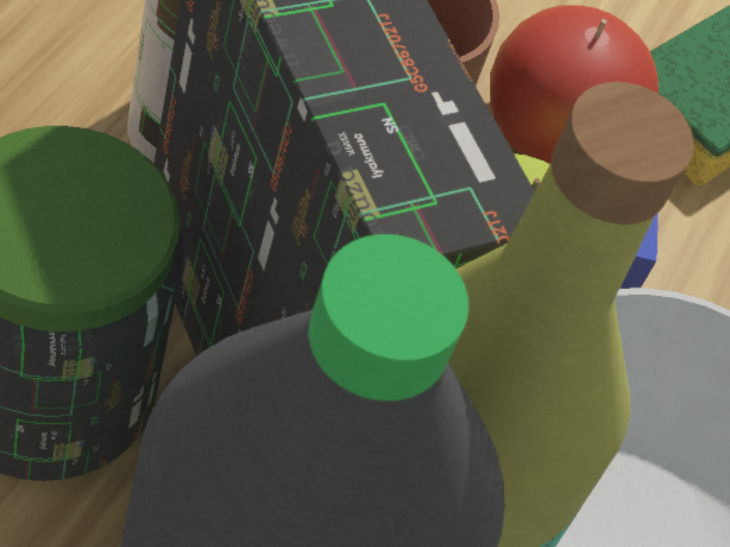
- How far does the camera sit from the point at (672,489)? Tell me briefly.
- Roughly 68.5 cm.
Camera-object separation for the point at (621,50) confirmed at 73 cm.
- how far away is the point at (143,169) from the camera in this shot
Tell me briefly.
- Depth: 58 cm.
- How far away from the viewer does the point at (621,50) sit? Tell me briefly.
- The camera is 73 cm from the point at (621,50).
